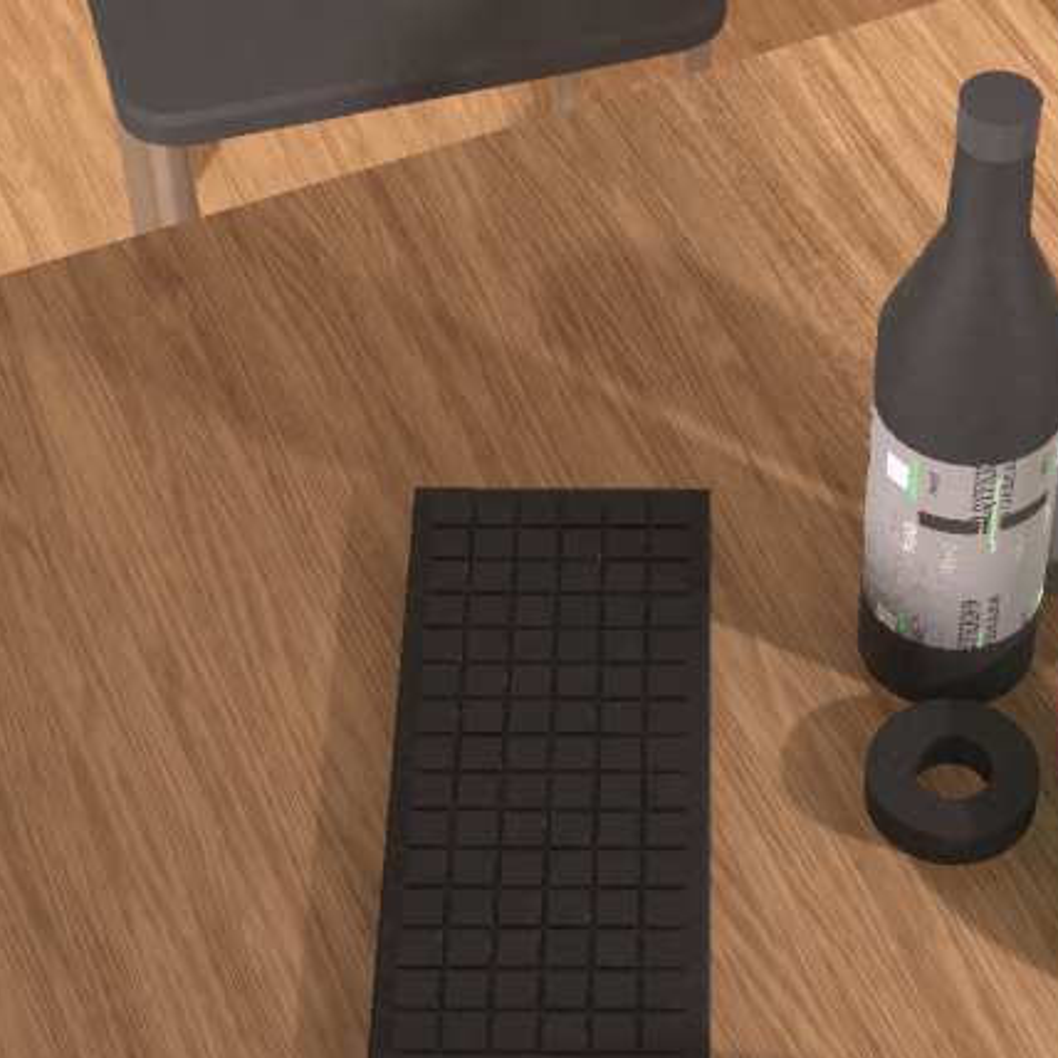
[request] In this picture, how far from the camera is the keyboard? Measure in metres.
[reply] 1.26
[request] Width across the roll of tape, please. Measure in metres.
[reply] 0.07
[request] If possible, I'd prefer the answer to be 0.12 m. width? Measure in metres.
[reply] 0.07
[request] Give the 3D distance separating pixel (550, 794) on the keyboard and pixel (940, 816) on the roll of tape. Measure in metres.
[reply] 0.16
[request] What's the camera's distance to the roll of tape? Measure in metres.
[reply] 1.25
